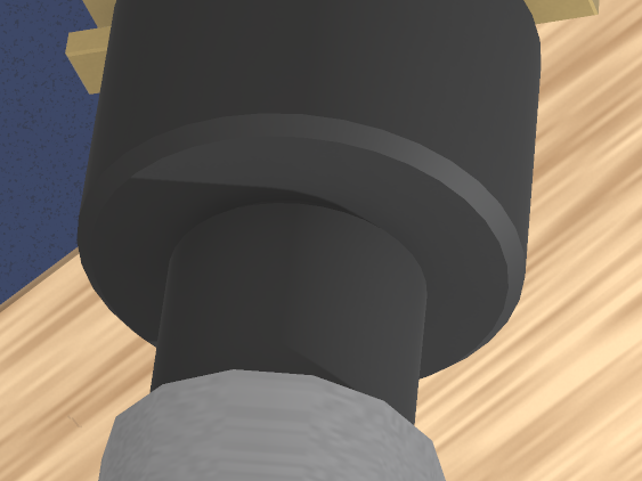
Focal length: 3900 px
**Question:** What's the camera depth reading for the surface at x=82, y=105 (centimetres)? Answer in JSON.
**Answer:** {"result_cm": 183.4}

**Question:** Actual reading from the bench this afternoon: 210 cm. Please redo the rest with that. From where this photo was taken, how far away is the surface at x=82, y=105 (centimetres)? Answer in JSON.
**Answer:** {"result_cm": 210}

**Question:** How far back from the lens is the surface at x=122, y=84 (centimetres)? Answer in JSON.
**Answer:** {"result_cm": 76.5}

